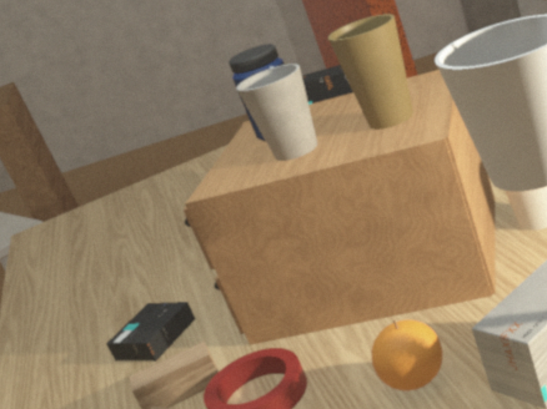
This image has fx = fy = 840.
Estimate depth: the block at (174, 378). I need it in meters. It's 0.9 meters away.
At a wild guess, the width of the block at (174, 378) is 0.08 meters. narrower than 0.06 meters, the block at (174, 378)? yes
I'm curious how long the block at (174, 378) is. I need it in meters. Looks like 0.09 meters.
